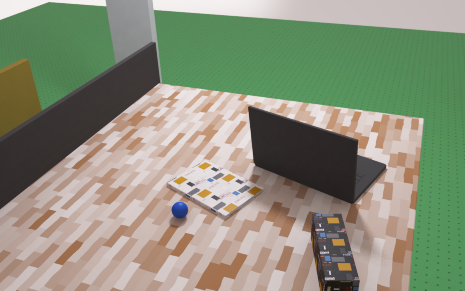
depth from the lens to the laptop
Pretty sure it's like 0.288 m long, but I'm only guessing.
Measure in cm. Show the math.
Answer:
True span ≈ 37.5 cm
Edge pixels: (250, 130), (375, 180)
Span in the image = √((375 - 250)² + (180 - 130)²) = 135 px
Focal length ≈ 470 px
Distance = focal length · true span / span in the image = 470 · 37.5 / 135 = 130.6 cm
